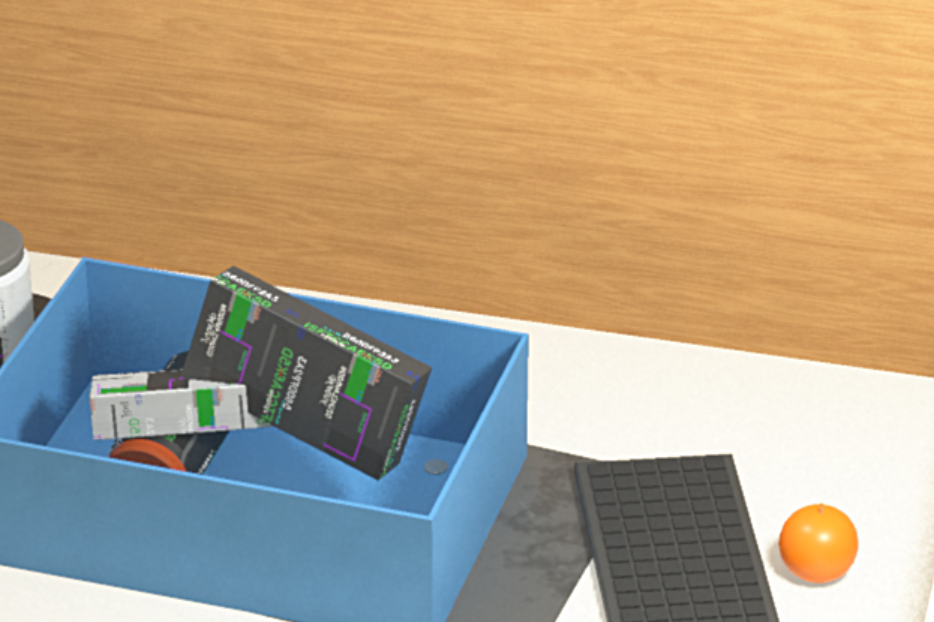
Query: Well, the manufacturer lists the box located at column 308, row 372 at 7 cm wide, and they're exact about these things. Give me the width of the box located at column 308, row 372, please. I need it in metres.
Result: 0.07 m
